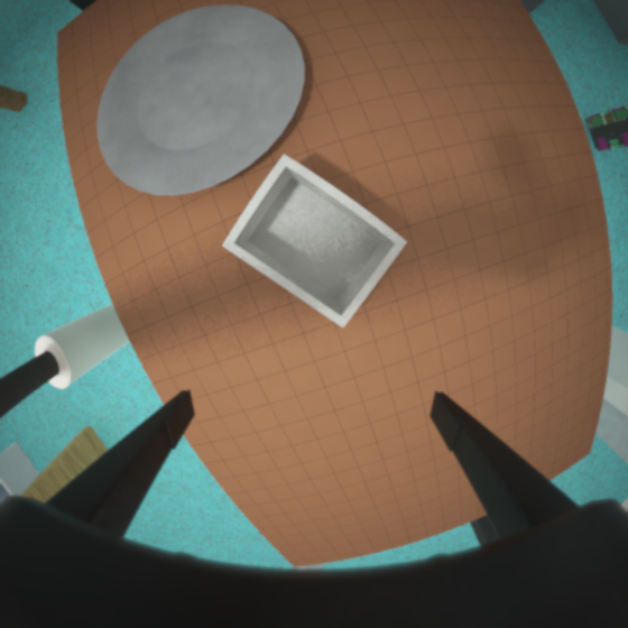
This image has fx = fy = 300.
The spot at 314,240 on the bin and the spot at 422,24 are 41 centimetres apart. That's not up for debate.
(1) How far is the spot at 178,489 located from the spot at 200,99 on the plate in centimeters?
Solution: 233.3 cm.
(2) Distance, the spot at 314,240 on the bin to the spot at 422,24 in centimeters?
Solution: 41 cm.
